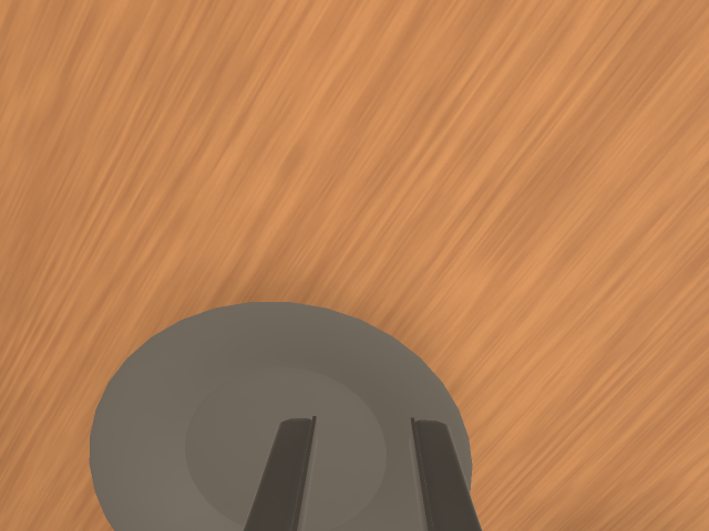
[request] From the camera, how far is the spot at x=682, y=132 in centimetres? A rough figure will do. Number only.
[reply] 18
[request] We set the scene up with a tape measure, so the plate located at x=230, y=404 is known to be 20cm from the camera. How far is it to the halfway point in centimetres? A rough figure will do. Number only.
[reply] 10
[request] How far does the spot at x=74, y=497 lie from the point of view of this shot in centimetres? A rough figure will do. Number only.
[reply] 22
